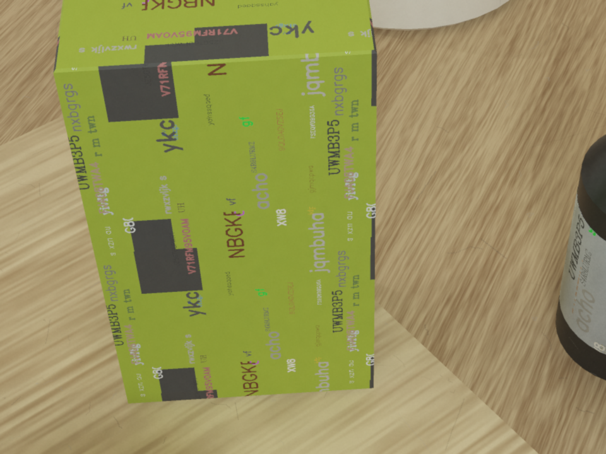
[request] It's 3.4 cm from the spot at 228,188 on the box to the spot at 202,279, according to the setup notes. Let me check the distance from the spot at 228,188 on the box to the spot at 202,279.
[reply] 3.4 cm.
